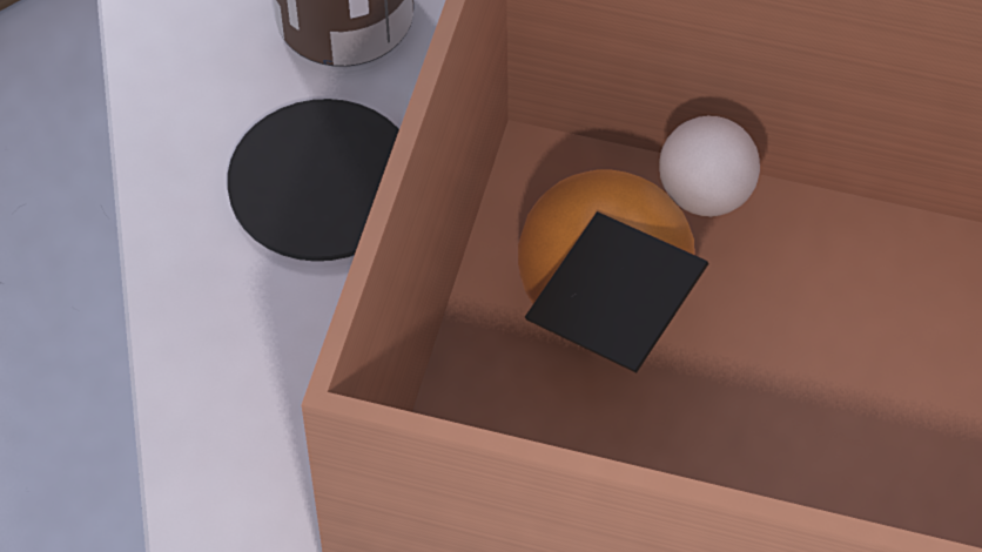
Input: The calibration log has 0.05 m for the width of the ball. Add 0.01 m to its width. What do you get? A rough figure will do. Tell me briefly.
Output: It works out to 0.06 m.
